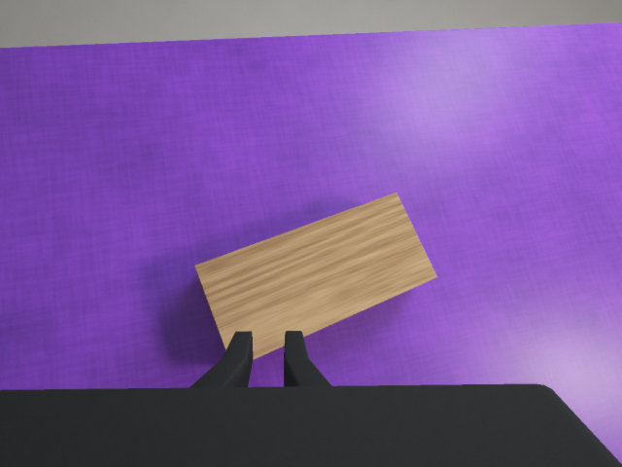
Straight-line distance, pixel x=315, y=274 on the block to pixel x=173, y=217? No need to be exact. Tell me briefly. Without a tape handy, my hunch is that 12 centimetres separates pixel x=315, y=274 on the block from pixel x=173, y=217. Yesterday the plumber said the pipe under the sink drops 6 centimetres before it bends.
Taking depth into account, pixel x=315, y=274 on the block and pixel x=173, y=217 are 9 centimetres apart.

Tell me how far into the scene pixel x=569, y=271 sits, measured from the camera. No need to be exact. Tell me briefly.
The distance between the lens and pixel x=569, y=271 is 29 centimetres.

